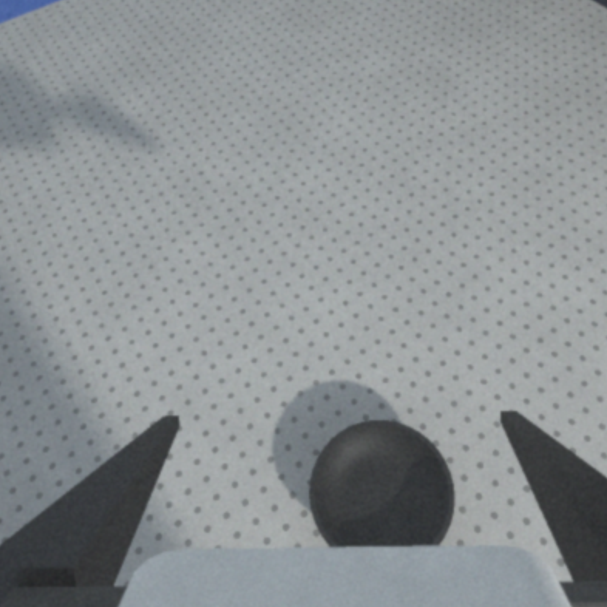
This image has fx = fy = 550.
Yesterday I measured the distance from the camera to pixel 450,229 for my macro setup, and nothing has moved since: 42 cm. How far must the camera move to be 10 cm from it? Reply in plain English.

That comes to 32 cm.

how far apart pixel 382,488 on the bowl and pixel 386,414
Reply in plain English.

Between pixel 382,488 on the bowl and pixel 386,414, the distance is 4.7 cm.

